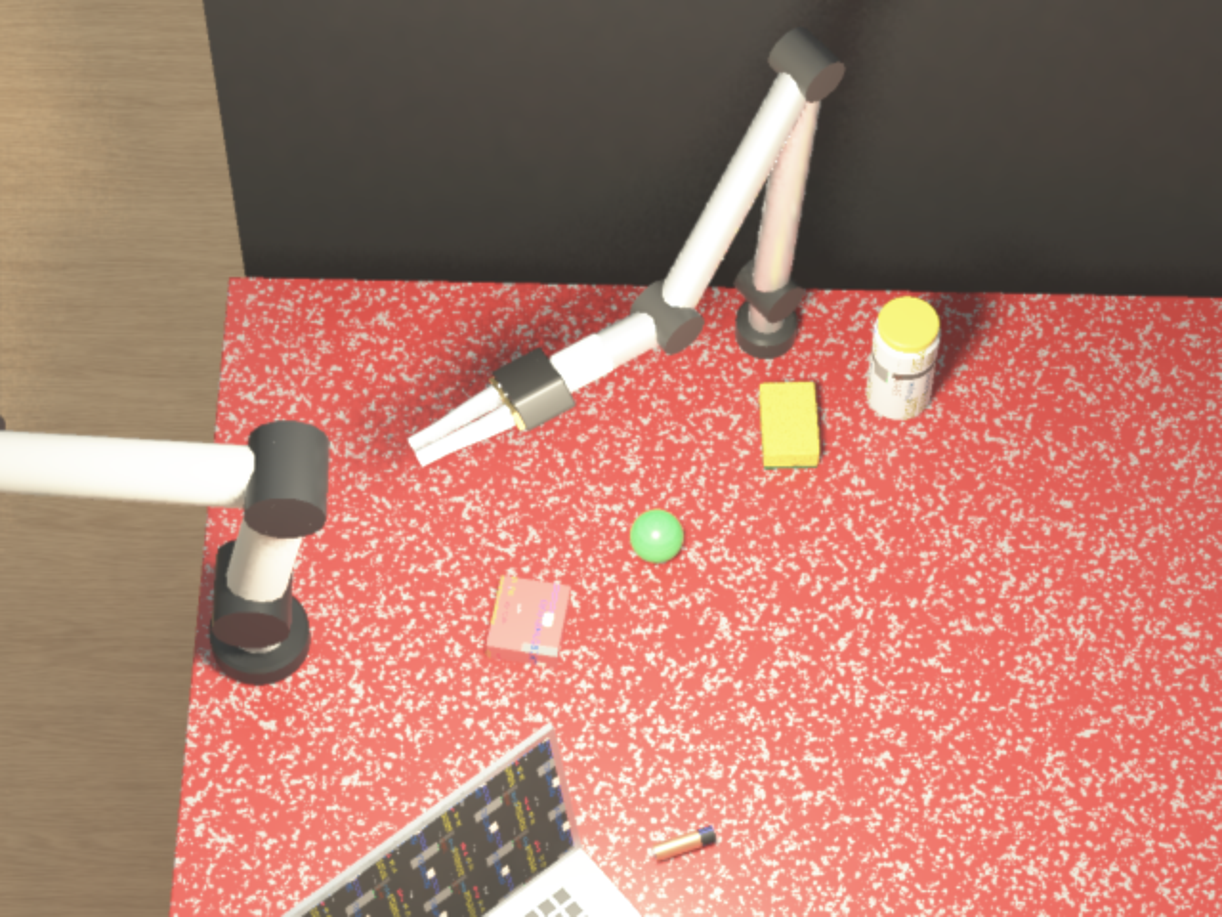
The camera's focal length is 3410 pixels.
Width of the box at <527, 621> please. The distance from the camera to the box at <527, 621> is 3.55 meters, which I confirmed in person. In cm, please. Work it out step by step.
Depth = 355.0 cm (your figure)
Endpoints: (494, 614), (563, 628)
Apparent span = √((563 − 494)² + (628 − 614)²) = 70 px
Actual span = depth × apparent span / focal length = 355.0 × 70 / 3410 = 7.3 cm
